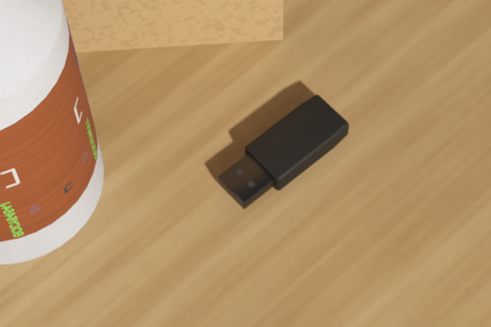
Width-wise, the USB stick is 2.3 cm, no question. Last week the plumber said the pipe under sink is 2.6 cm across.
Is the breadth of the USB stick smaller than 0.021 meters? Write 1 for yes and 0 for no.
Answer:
0
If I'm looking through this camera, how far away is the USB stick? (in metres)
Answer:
0.498
